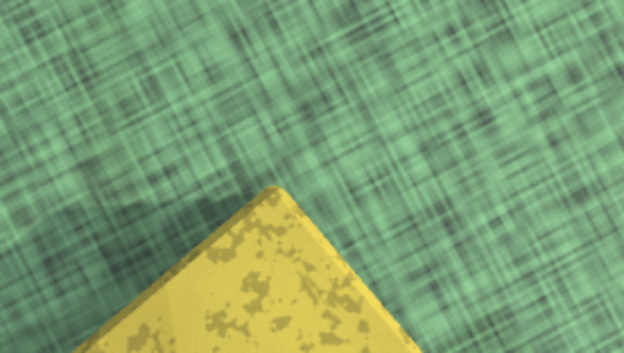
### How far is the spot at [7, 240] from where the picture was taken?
0.206 m

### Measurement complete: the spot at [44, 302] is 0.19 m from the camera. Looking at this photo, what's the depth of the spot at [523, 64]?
0.2 m

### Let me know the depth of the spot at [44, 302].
0.19 m

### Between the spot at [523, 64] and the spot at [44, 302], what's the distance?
0.126 m

